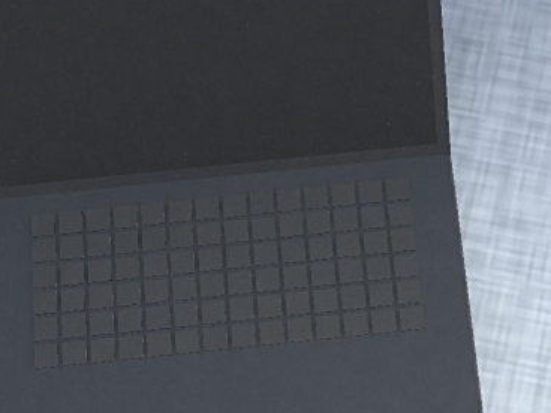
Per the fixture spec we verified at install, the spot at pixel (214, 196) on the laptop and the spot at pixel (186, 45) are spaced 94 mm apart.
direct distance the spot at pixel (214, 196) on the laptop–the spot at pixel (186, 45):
94 mm
